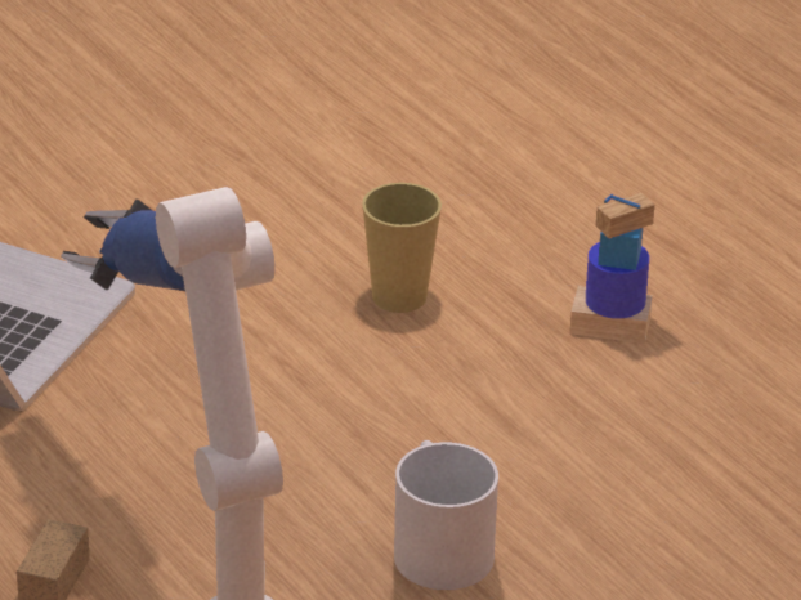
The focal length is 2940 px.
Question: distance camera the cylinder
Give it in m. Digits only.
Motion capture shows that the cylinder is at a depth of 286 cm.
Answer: 2.86

